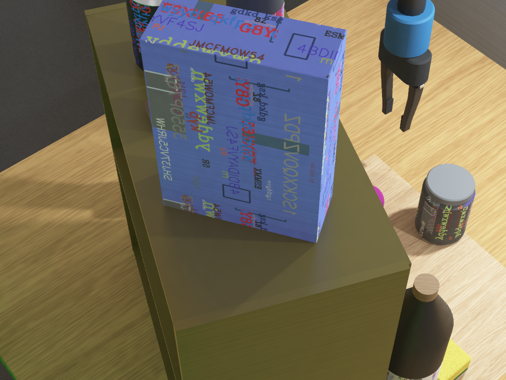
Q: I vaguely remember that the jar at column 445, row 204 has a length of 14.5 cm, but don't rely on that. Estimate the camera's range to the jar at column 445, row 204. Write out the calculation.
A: True size ≈ 13.4 cm
Opposite edges: (433, 243), (456, 164)
Apparent size = √((456 − 433)² + (243 − 164)²) = 82 px
Focal length ≈ 900 px
Depth = focal length × true size ÷ apparent size = 900 × 13.4 ÷ 82 = 147.1 cm
